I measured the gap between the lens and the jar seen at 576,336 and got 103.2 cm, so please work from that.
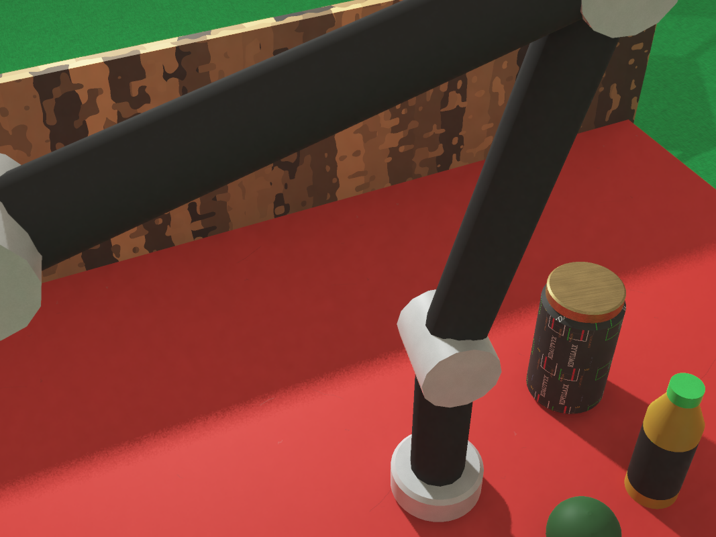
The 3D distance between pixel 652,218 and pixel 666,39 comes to 284.6 cm.
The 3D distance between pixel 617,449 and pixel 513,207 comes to 46.4 cm.
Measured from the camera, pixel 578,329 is 102.4 cm away.
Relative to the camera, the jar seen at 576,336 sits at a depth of 103.2 cm.
